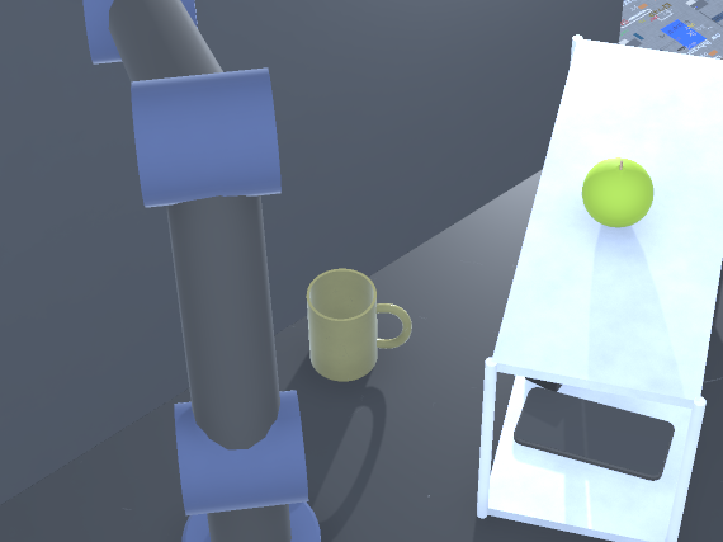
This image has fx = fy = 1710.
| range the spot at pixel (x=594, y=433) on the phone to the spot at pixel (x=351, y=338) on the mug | 0.3 m. |
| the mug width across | 0.1 m. |
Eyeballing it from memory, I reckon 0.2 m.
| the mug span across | 0.1 m. |
